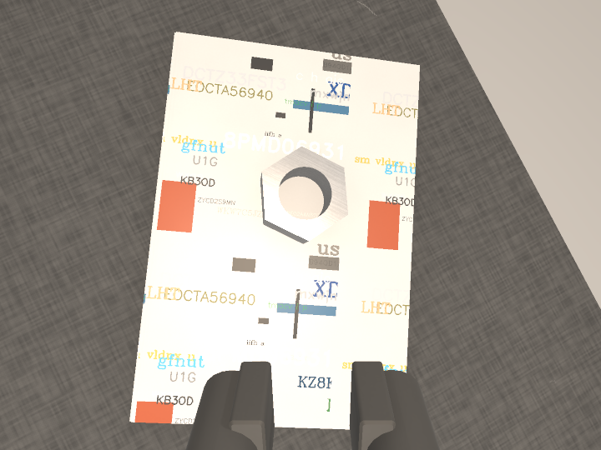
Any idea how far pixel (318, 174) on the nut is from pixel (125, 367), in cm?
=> 13.4cm.
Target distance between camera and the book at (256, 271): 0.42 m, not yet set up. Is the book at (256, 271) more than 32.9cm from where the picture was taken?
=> No.
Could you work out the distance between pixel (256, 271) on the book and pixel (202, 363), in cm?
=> 5cm.
